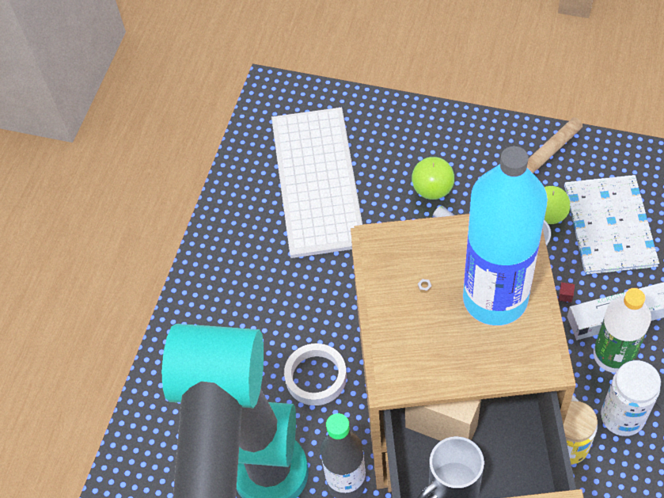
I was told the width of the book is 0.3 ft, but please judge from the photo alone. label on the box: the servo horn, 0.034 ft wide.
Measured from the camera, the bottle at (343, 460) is 4.9 ft away.
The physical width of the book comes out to 0.4 ft.
